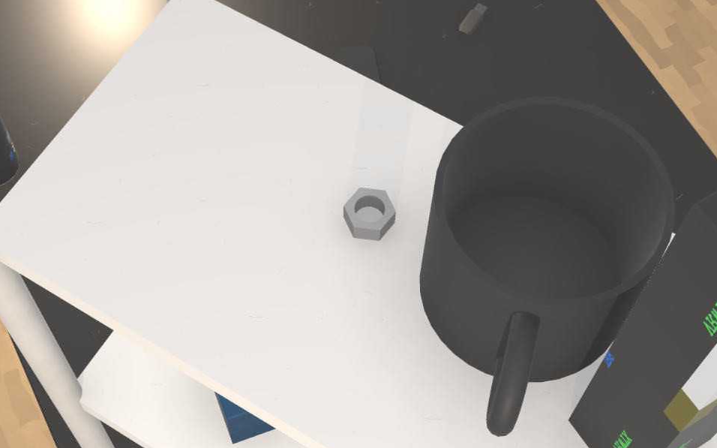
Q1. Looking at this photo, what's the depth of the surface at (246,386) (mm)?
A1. 475 millimeters

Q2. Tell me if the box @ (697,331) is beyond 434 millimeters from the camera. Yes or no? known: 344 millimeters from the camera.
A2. no

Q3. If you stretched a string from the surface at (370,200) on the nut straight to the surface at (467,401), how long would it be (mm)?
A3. 96 millimeters

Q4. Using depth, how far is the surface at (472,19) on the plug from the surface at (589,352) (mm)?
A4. 910 millimeters

